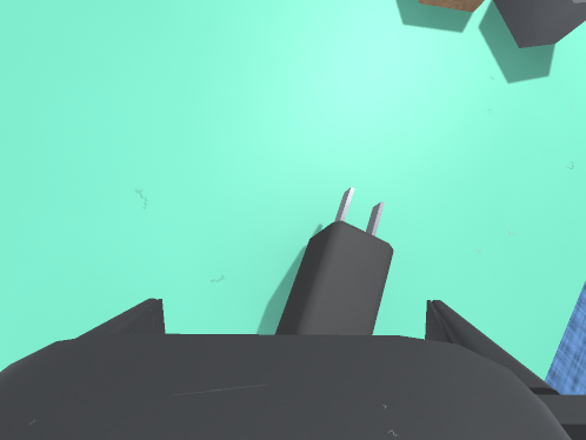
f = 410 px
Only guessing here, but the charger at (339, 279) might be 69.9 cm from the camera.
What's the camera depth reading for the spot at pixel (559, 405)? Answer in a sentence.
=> That's 5.9 cm.
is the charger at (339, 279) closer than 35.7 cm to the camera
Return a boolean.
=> true
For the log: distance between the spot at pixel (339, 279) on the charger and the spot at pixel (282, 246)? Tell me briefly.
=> approx 3.3 cm
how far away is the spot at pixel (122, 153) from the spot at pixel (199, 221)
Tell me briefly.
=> Straight line: 3.4 cm.
